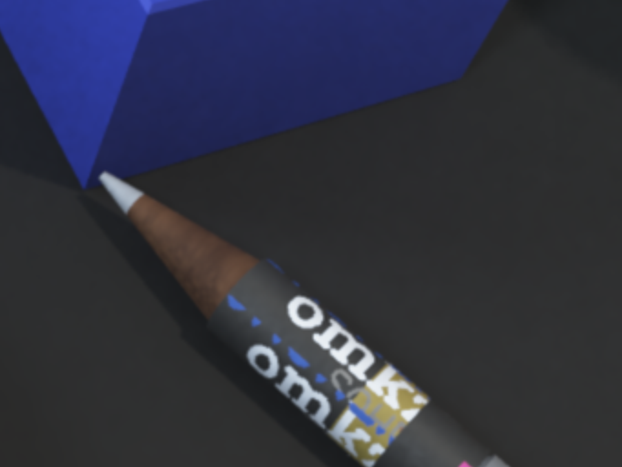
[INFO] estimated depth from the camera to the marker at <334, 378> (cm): 37
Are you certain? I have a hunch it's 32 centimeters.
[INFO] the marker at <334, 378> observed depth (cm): 37
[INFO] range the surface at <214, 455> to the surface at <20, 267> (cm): 5.2
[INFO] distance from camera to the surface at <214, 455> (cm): 37.3
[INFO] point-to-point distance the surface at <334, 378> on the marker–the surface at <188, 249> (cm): 3.8
